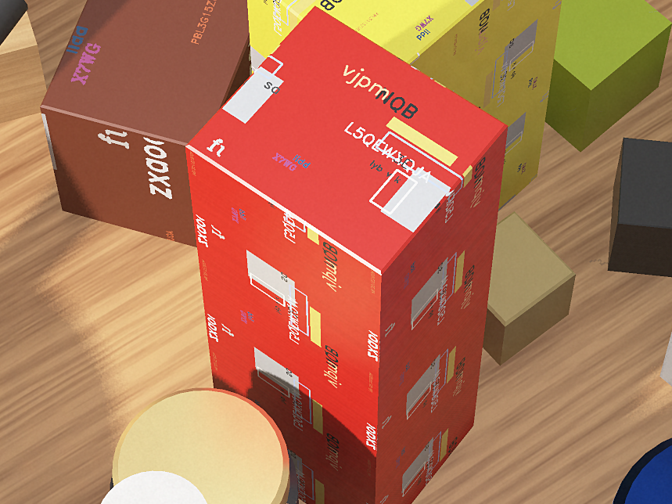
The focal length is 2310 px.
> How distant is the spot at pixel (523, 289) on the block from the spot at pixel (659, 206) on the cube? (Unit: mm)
62
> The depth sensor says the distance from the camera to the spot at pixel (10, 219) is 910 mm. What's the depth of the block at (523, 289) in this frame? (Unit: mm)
854
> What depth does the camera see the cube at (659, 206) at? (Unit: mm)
868
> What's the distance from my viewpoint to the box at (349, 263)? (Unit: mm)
664
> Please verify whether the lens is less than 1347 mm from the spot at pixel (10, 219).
yes
